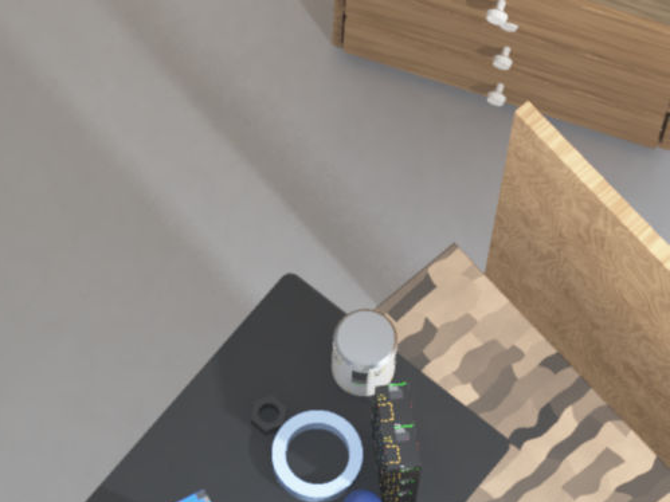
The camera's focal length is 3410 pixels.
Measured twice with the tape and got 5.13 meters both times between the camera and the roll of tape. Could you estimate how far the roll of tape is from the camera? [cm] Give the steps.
Depth ≈ 513.0 cm (from the question)
No estimate is needed, so the answer is 513.0 cm.
